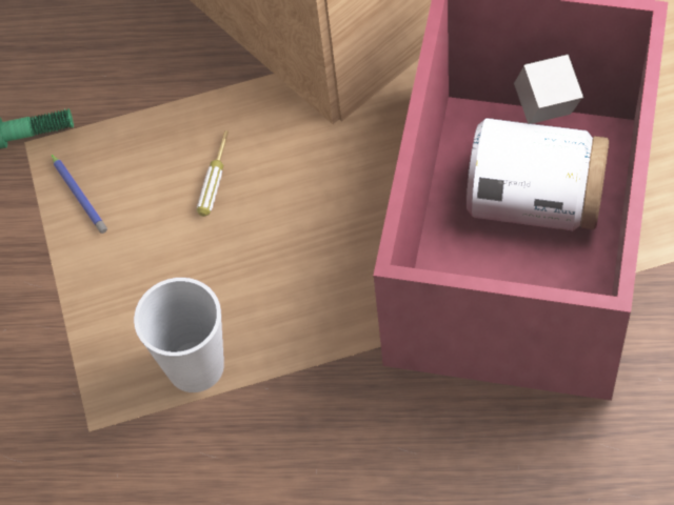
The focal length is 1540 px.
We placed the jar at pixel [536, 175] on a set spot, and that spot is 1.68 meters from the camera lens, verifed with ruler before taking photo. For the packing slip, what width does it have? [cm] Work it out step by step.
Depth ≈ 168.0 cm (as stated)
Edges: (469, 166), (602, 184)
Span in pixels = sqrt((602 - 469)^2 + (184 - 166)^2) = 134 px
Real span = depth * span in pixels / focal length = 168.0 * 134 / 1540 = 14.6 cm
